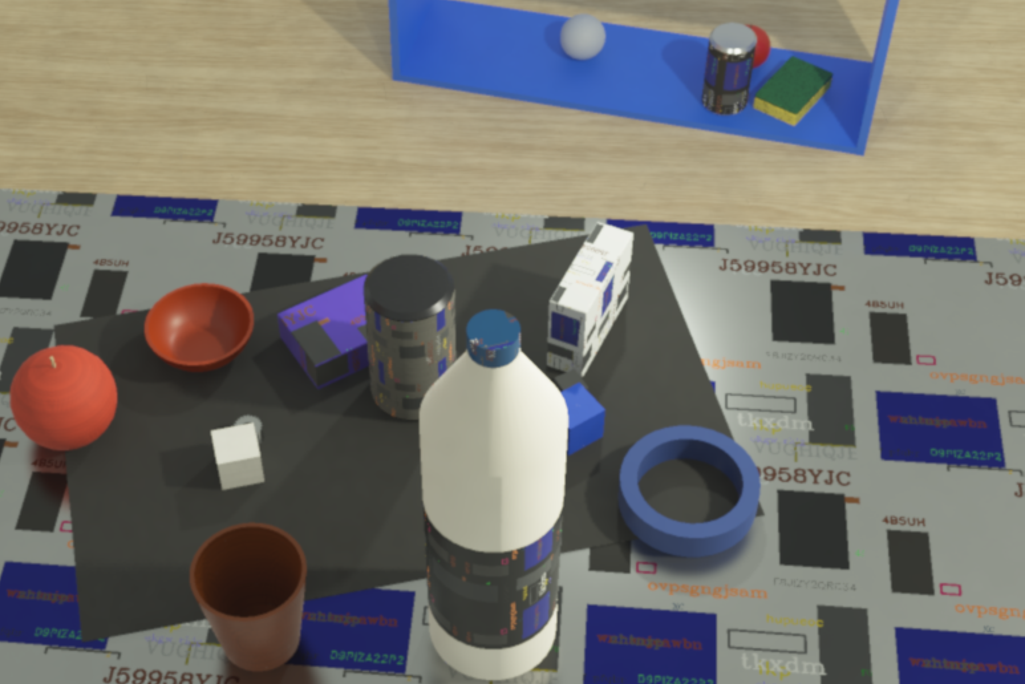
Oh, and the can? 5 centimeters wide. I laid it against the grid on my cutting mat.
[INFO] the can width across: 5 centimeters
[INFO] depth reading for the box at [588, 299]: 101 centimeters
